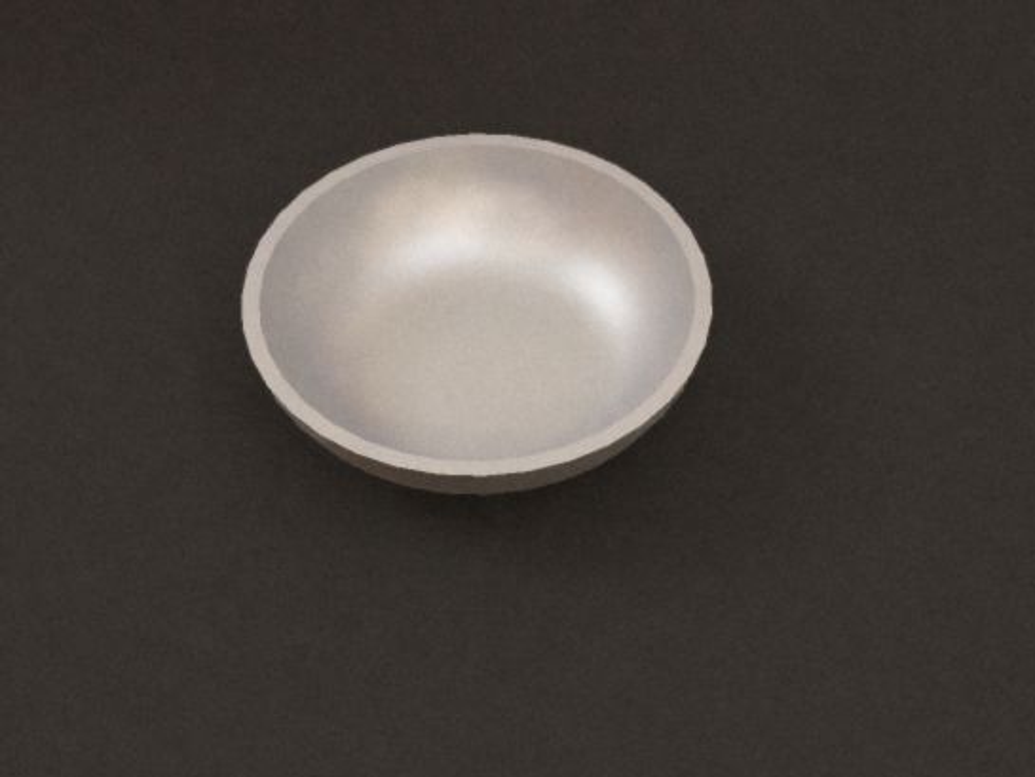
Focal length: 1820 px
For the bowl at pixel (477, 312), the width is 8.1 cm.
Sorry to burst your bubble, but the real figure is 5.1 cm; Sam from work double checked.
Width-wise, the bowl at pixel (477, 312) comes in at 5.1 cm.
